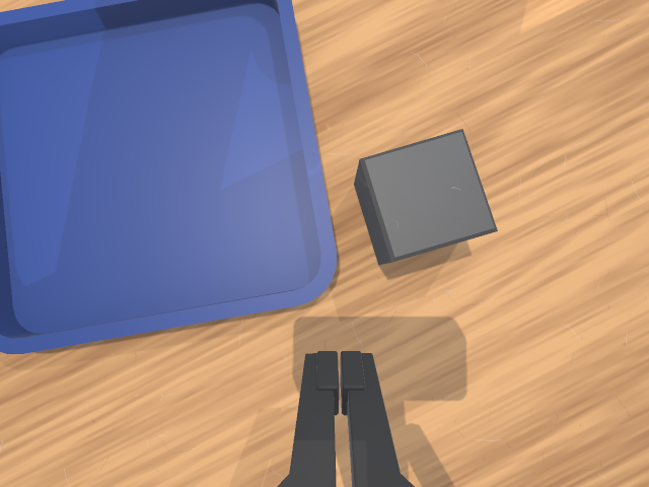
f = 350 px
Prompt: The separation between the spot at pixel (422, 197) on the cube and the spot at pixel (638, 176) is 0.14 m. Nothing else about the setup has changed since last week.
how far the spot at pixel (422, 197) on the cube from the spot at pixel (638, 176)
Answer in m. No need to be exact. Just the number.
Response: 0.14

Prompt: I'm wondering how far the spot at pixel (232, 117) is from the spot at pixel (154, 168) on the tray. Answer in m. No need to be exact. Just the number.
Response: 0.05

